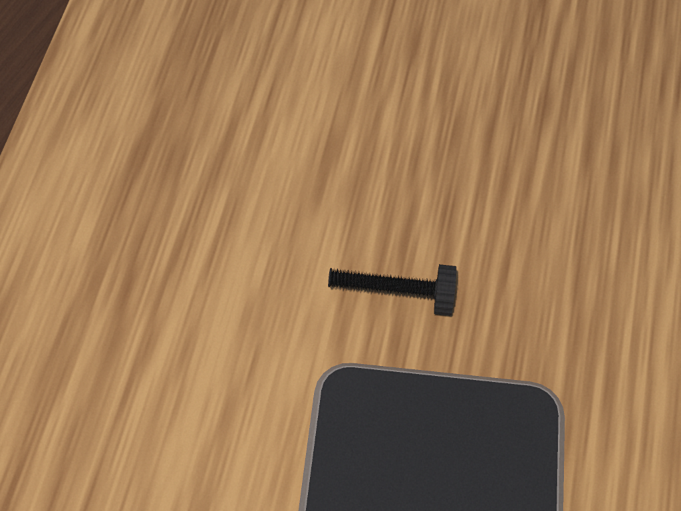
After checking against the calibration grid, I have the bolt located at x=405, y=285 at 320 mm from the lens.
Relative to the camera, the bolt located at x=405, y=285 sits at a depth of 320 mm.
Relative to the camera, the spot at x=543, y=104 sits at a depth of 362 mm.
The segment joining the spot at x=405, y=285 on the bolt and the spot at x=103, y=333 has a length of 88 mm.
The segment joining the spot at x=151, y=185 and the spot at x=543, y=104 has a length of 128 mm.
